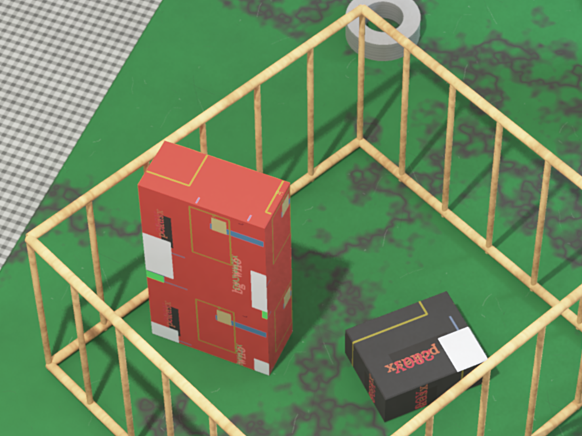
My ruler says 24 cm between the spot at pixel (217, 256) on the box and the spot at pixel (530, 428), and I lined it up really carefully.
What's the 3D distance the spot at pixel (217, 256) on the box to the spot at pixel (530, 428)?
24 cm
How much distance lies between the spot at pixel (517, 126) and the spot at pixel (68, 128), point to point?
Approx. 106 cm
